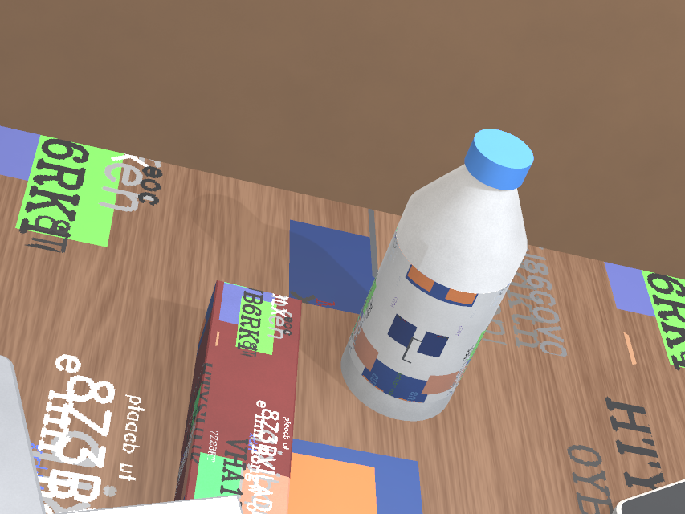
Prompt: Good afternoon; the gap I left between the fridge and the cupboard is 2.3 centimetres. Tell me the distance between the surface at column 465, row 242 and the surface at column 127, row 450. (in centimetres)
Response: ~18.9 centimetres

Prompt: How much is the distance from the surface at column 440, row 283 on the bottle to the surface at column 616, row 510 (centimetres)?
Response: ~15.8 centimetres

